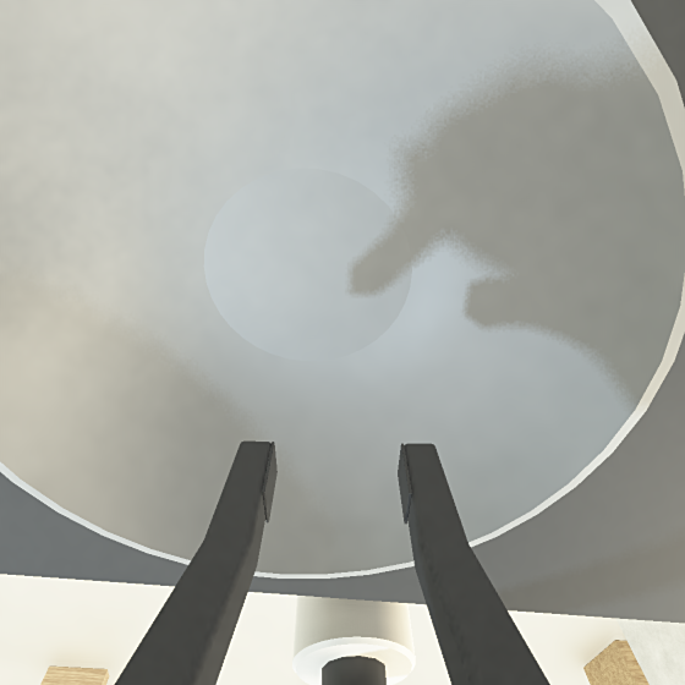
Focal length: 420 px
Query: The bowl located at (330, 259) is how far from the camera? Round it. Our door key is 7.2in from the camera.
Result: Estimated at 6in.
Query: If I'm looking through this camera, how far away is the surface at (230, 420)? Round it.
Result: Roughly 7in.
